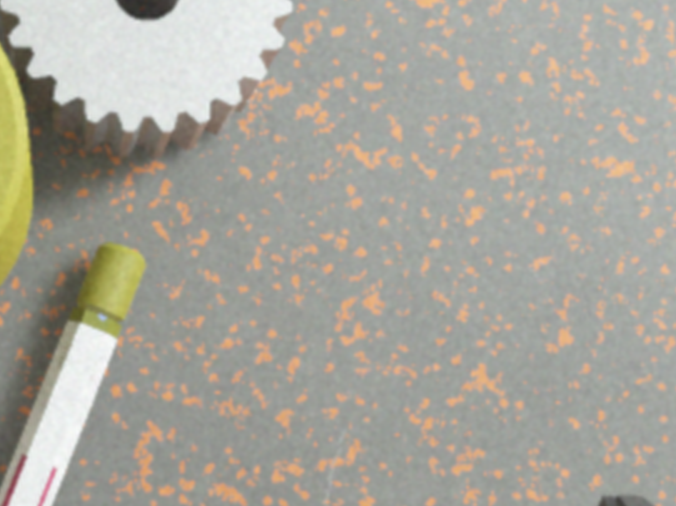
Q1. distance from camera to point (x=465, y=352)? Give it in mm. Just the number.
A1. 194

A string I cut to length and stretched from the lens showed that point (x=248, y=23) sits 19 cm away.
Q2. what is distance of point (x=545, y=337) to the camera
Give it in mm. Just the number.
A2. 216

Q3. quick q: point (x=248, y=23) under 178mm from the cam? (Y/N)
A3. N

